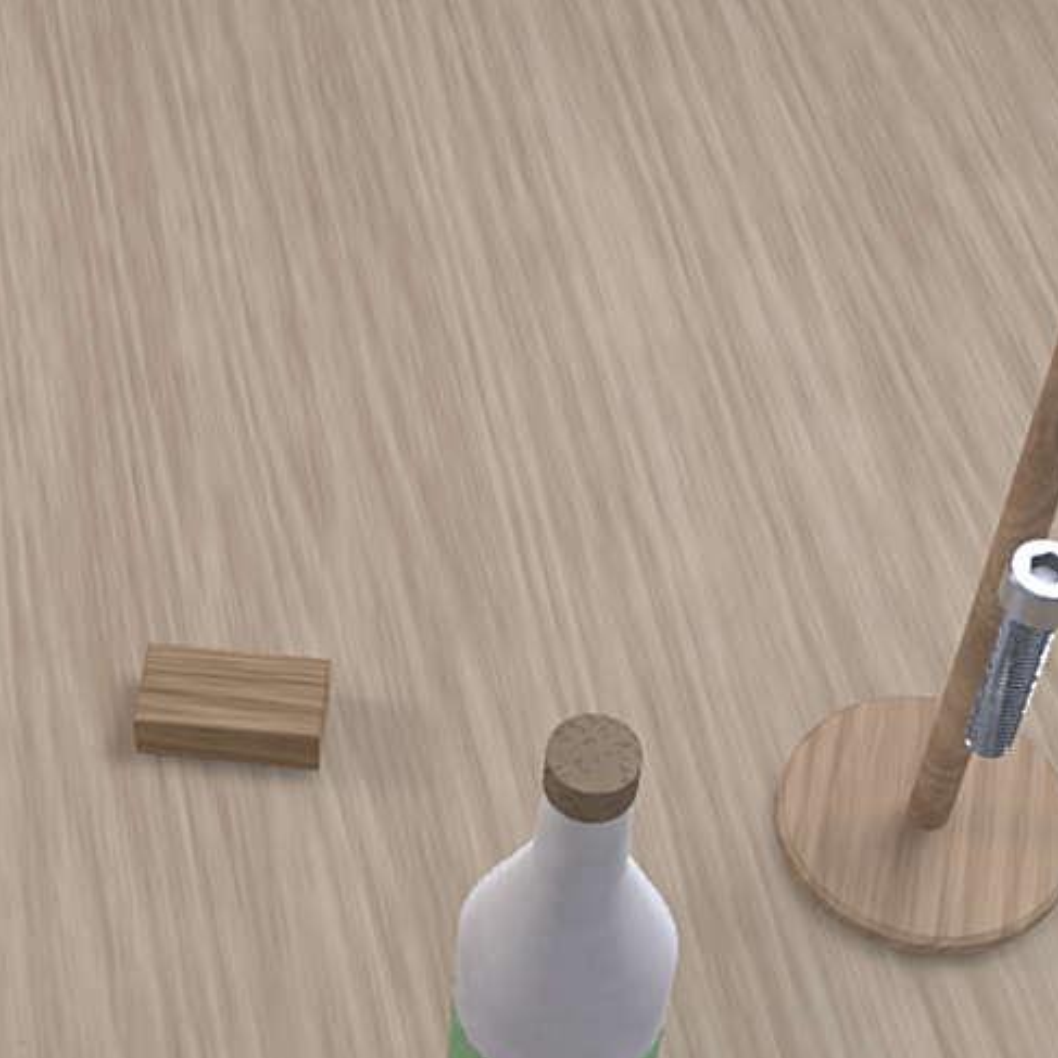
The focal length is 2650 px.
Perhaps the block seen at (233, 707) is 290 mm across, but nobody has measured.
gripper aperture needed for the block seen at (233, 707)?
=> 49 mm
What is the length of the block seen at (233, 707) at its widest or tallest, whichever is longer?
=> 83 mm
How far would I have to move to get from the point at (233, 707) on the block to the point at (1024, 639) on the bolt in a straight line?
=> 421 mm
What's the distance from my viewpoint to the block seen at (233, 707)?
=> 1167 mm
